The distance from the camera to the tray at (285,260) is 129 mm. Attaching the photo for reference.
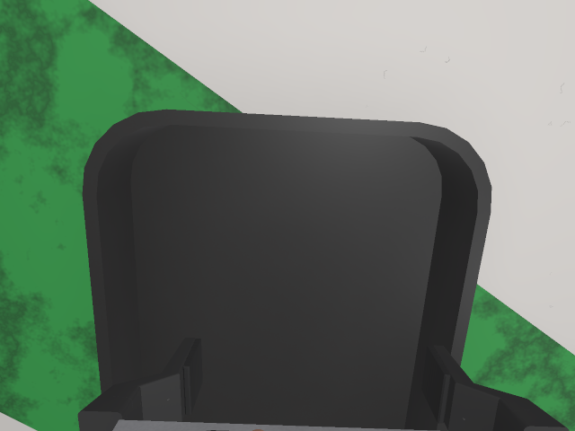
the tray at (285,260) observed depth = 129 mm
